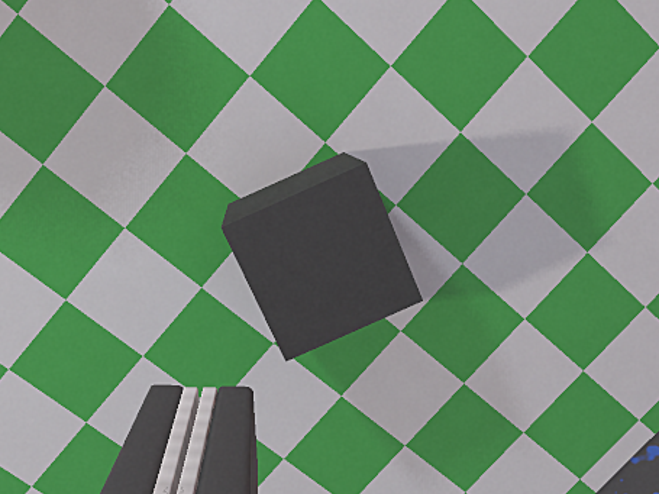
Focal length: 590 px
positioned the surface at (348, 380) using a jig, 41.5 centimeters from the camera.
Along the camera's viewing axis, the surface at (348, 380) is 41.5 centimeters out.
